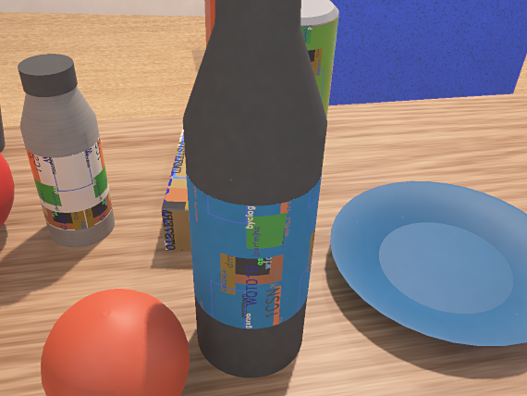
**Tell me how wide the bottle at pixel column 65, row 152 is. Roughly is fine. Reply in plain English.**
About 4 centimetres.

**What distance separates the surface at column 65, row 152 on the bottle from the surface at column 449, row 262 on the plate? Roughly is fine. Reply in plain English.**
approx 25 centimetres

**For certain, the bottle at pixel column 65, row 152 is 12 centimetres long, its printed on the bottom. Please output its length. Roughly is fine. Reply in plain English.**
It's 12 centimetres long.

